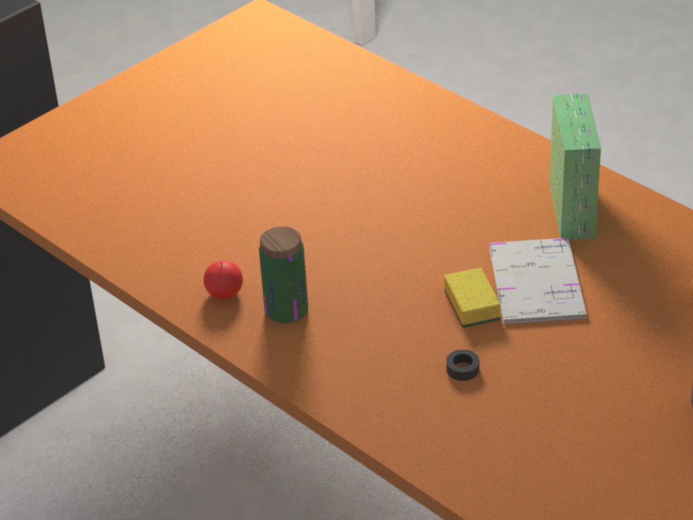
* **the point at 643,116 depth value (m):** 4.7
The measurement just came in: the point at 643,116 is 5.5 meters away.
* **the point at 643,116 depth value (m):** 5.5
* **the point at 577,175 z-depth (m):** 3.3
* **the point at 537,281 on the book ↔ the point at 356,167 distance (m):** 0.5
